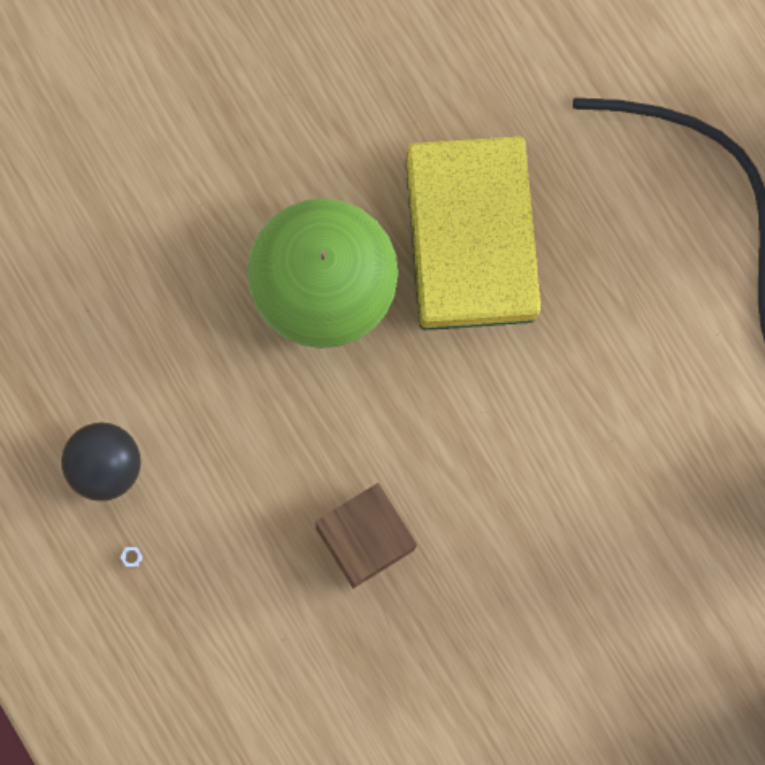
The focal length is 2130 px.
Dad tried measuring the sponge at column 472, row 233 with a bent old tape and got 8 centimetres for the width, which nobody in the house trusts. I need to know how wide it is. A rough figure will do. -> 6 centimetres
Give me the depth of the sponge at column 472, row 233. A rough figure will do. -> 110 centimetres
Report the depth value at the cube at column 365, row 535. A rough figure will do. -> 106 centimetres
